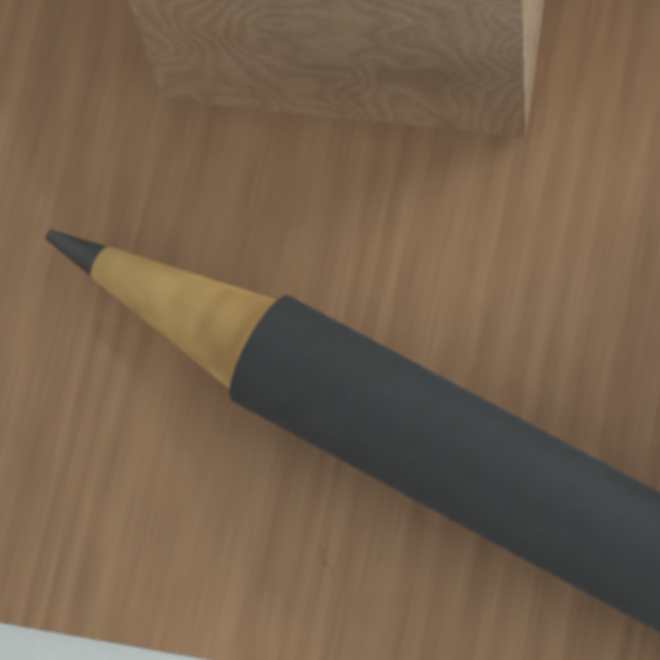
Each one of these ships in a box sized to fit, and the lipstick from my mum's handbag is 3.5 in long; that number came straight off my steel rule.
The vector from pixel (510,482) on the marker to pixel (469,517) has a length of 0.4 in.
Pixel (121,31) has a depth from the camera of 16.1 in.
